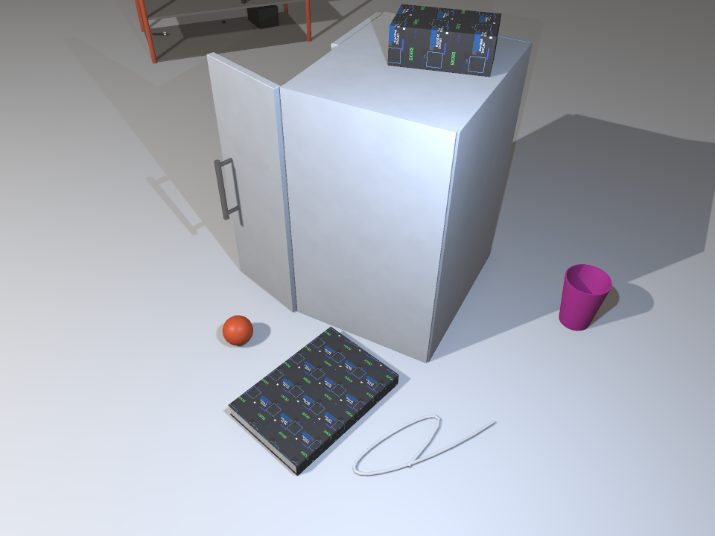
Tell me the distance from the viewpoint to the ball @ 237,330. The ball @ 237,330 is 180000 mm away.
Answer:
It looks closer to 1133 mm, so I'd double-check that 180000 mm.
